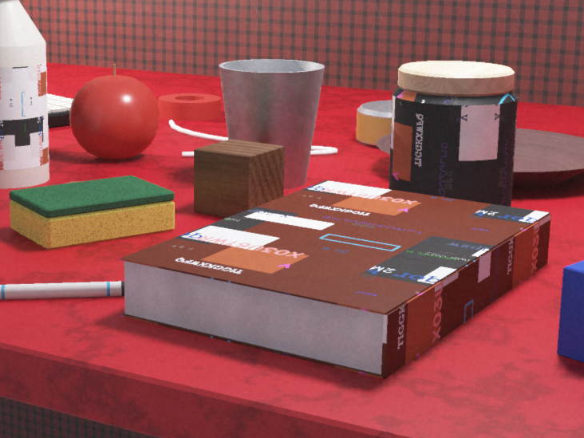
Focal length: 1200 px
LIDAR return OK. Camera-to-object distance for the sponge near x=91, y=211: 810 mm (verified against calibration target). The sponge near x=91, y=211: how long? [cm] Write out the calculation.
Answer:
Depth ≈ 81.0 cm (your figure)
Edges: (10, 222), (173, 202)
Span in the image = √((173 - 10)² + (222 - 202)²) = 164 px
Actual span = depth × span in the image / focal length = 81.0 × 164 / 1200 = 11.1 cm
